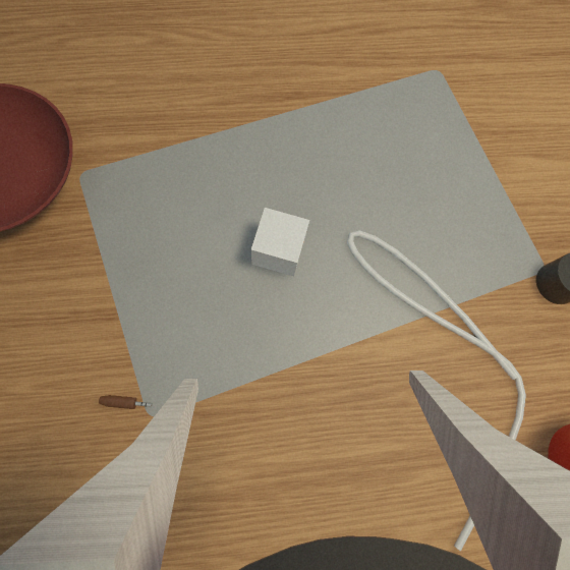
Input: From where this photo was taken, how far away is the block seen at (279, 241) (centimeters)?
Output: The camera is 39 cm from the block seen at (279, 241).
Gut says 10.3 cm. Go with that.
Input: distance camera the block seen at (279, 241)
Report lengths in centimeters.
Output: Close to 39 cm.
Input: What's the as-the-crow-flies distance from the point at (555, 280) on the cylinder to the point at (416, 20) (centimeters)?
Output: About 32.7 cm apart.
